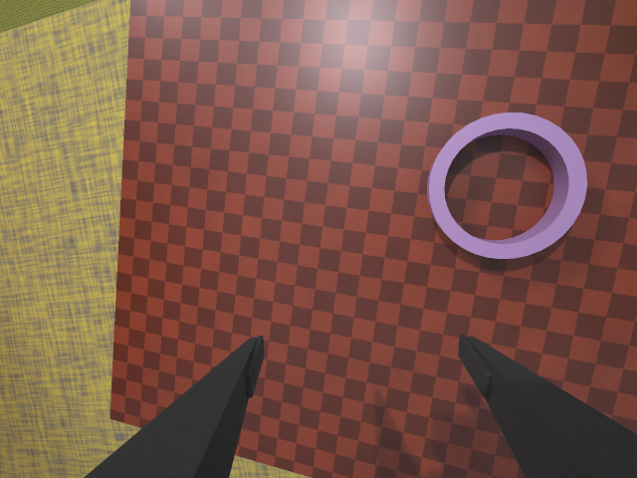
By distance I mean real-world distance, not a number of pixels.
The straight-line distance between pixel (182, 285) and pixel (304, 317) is 12 centimeters.
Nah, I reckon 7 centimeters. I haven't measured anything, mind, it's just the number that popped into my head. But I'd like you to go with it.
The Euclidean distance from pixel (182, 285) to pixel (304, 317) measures 12 centimeters.
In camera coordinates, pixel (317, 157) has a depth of 30 centimeters.
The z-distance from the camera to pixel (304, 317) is 31 centimeters.
